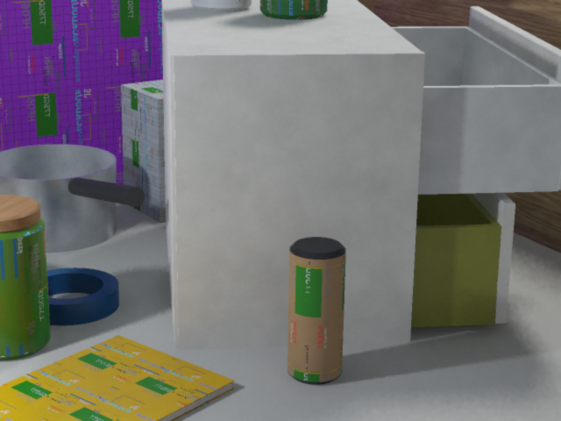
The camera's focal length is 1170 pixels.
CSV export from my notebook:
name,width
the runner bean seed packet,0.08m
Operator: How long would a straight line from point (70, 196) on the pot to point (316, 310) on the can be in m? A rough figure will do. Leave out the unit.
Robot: 0.47
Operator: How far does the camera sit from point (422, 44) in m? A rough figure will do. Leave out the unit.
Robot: 1.5
